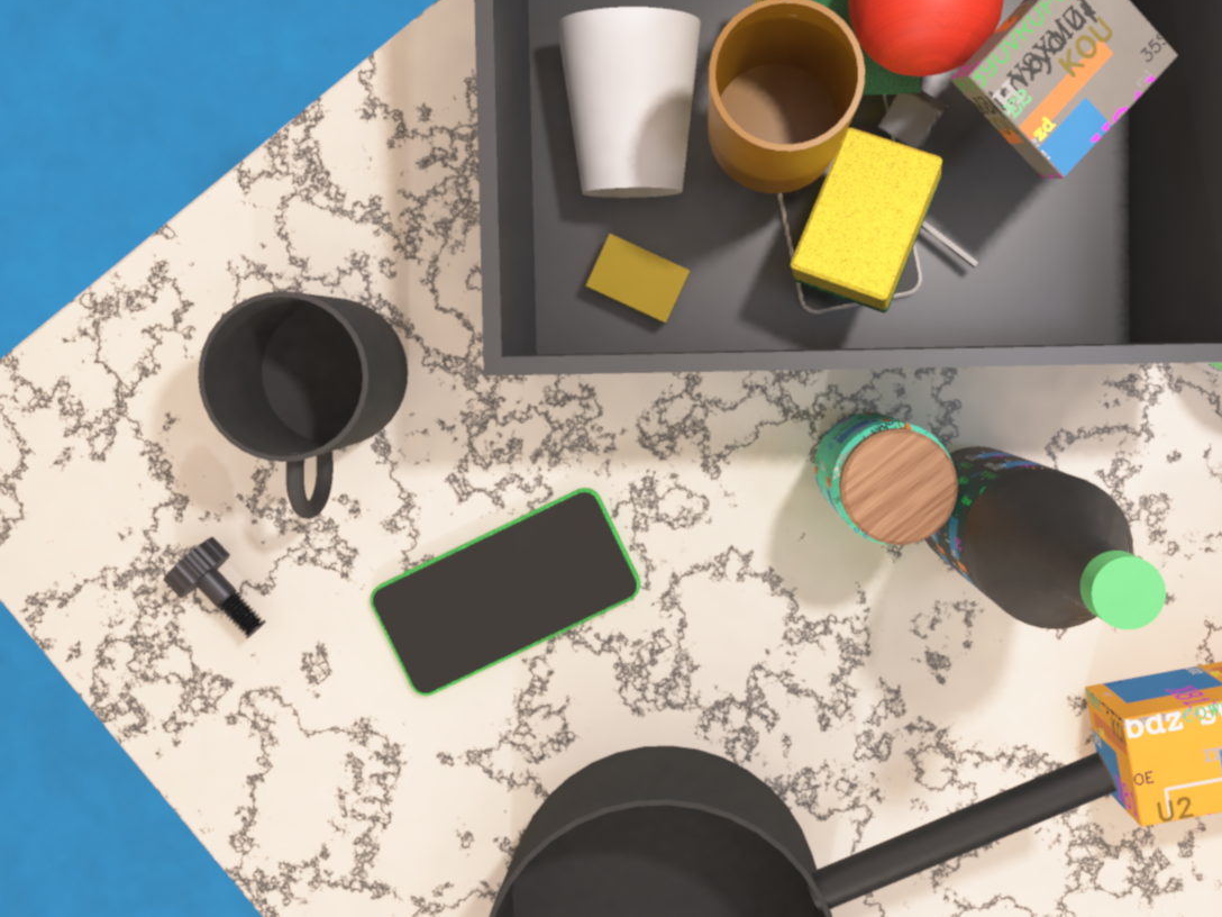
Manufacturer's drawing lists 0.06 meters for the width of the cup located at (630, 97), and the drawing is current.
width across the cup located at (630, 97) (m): 0.06
